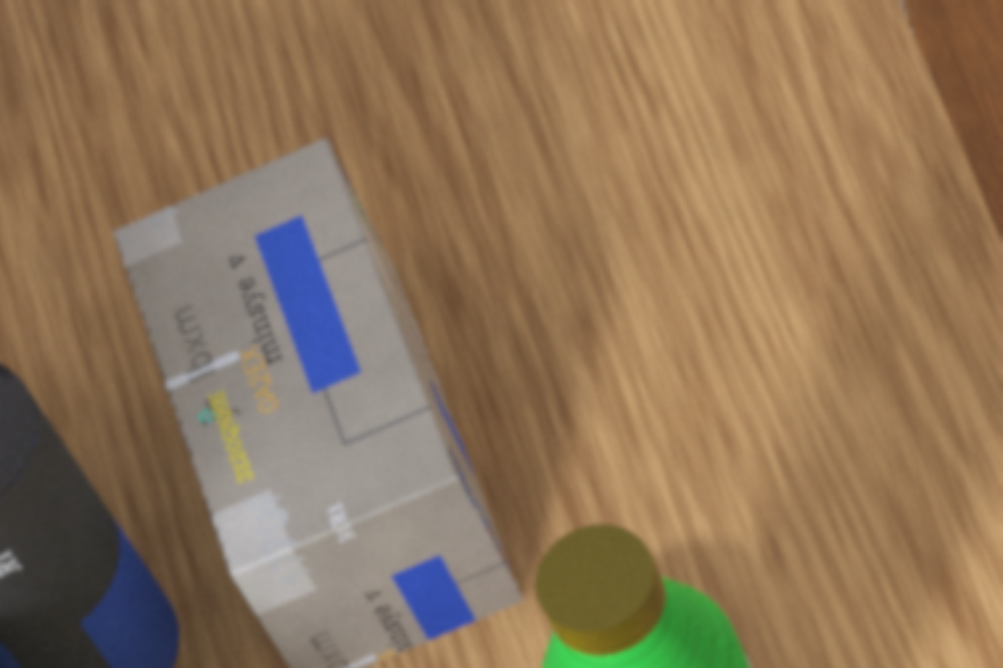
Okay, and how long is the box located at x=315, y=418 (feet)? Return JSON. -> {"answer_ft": 0.5}
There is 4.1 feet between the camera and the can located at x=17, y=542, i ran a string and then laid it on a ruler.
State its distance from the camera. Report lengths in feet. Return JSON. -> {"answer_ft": 4.1}
